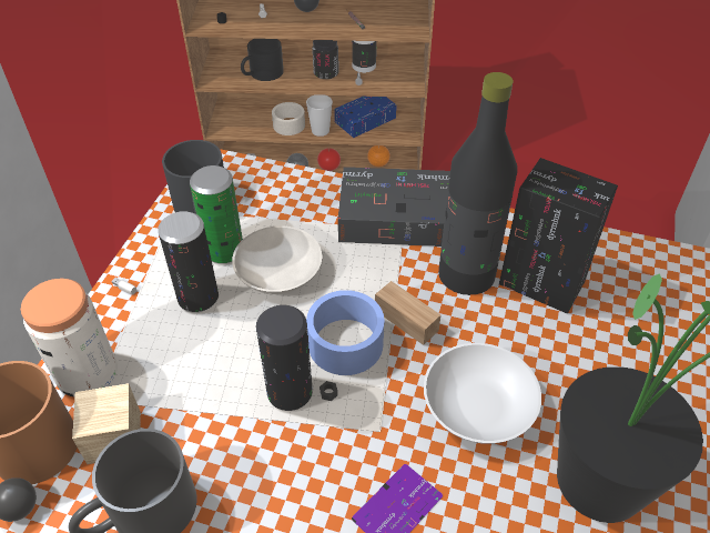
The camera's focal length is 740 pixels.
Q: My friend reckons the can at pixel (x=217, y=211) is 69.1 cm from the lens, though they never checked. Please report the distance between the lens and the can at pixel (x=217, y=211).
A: 92.9 cm
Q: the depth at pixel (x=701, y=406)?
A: 85.4 cm
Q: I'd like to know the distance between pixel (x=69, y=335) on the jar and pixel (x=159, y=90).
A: 193.7 cm
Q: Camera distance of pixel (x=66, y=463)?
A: 80.5 cm
